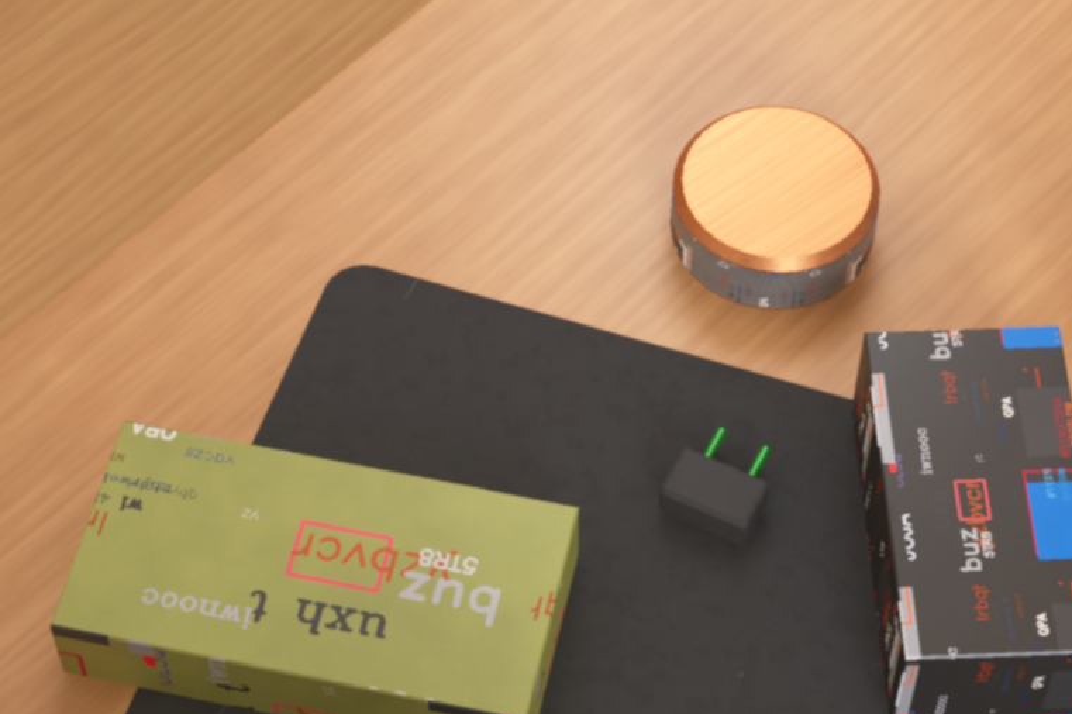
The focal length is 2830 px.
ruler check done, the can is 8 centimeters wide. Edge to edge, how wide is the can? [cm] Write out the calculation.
True size = 8.0 cm, as given
There's nothing to calculate: the width is 8.0 cm.
